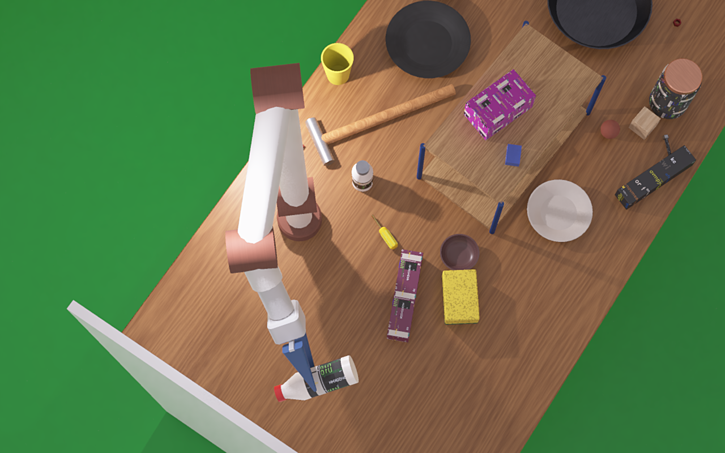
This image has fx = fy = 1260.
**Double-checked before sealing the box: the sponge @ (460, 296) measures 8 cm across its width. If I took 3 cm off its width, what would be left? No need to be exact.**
5 cm

